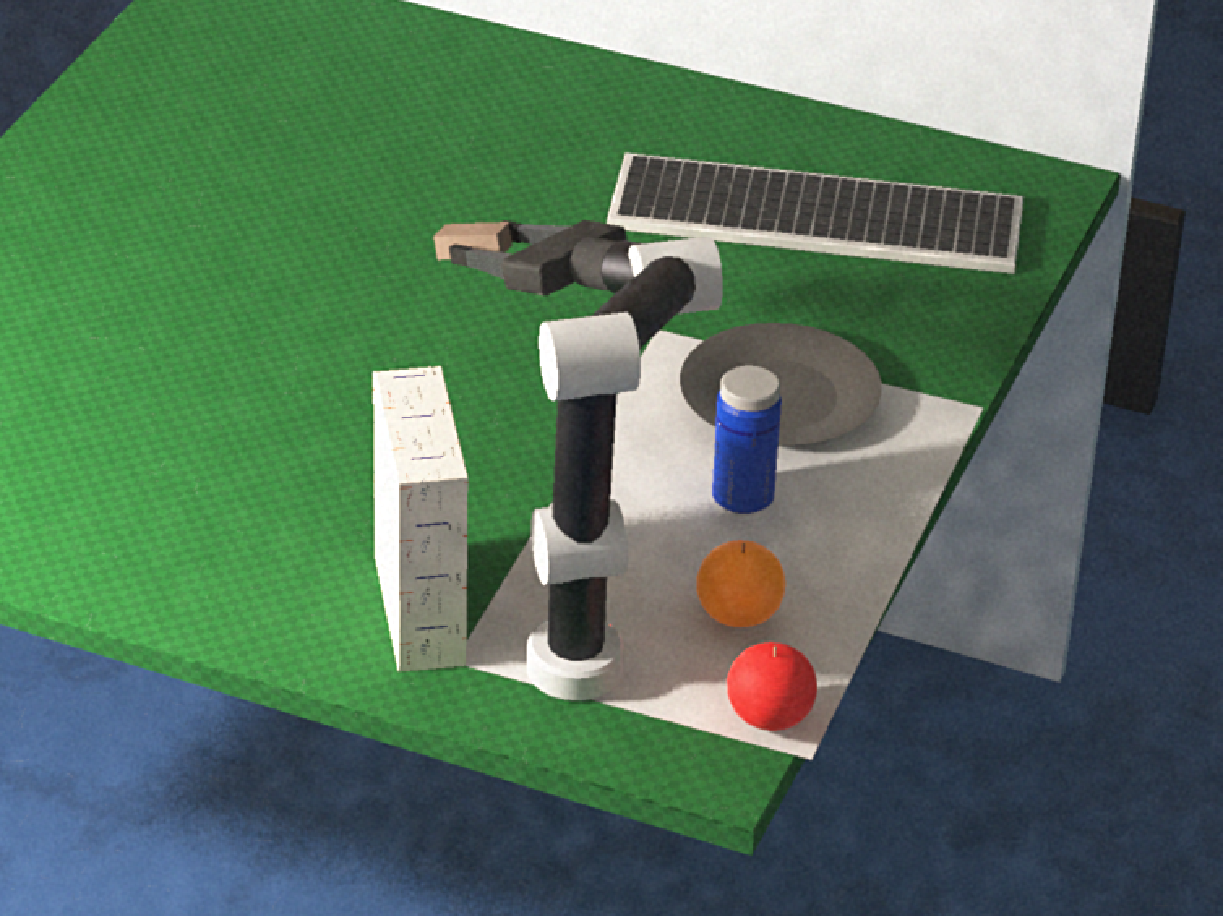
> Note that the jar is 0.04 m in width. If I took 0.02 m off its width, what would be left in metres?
0.02
